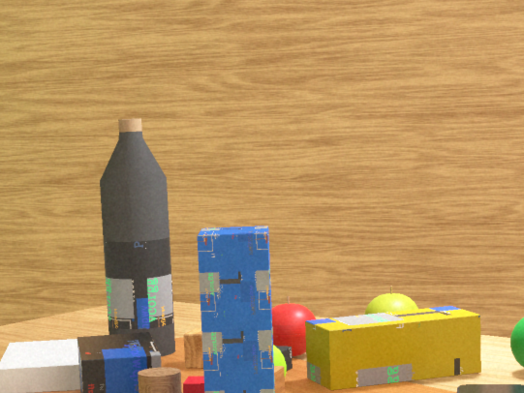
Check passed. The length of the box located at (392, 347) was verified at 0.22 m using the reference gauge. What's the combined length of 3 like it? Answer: 0.66 m
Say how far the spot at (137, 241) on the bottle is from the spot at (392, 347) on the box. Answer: 0.41 m
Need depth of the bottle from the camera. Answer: 1.82 m
